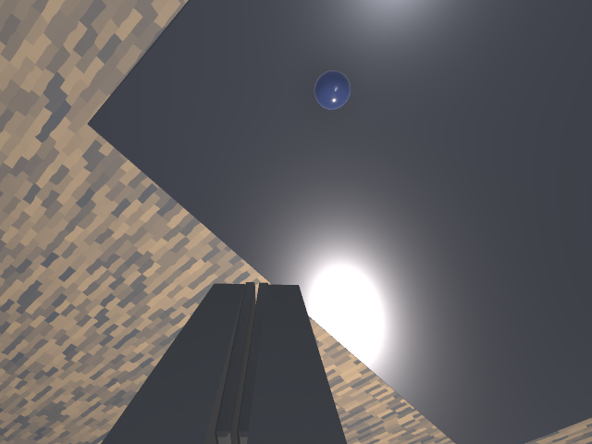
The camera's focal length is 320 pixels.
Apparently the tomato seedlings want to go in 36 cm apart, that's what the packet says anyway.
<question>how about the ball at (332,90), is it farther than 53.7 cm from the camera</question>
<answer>no</answer>
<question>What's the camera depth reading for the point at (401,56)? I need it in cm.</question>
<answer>I'd estimate 35.7 cm.</answer>
